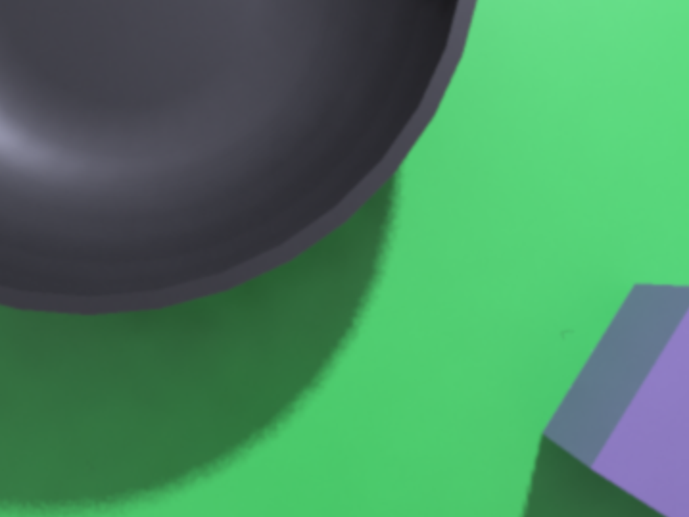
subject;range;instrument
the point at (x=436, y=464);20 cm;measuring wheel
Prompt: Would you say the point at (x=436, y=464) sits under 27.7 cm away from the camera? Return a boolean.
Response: true

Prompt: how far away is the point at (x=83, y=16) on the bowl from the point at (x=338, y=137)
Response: 5.6 cm

